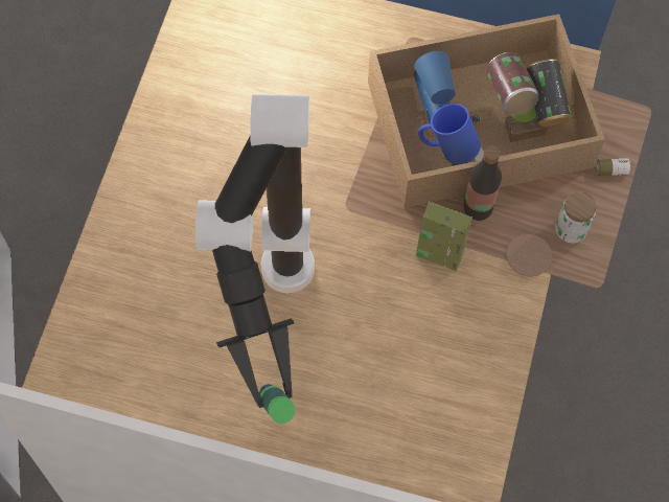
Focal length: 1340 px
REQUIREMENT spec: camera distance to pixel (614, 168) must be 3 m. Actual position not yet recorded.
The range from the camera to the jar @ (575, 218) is 2.57 m.
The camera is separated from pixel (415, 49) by 2.72 m.
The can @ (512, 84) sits 2.62 m from the camera.
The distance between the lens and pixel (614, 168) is 2.7 m.
